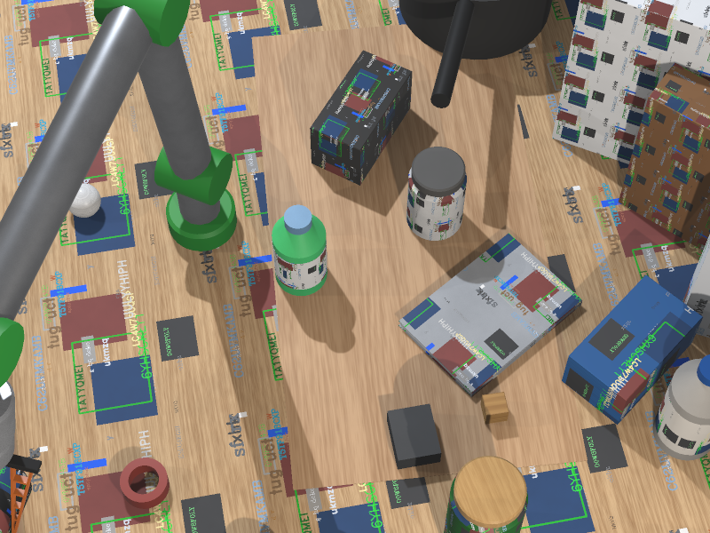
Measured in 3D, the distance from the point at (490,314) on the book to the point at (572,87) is 0.28 meters.
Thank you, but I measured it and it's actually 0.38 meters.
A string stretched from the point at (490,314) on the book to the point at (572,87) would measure 0.38 meters.
